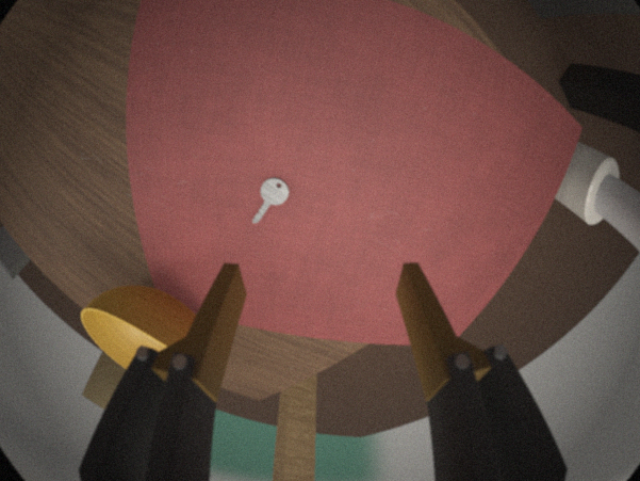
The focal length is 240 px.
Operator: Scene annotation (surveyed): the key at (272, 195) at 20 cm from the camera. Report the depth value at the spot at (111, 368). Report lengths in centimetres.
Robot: ~133.2 centimeters
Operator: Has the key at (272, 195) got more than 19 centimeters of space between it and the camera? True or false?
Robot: true
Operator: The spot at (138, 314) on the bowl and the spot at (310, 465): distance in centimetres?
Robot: ~166.4 centimeters
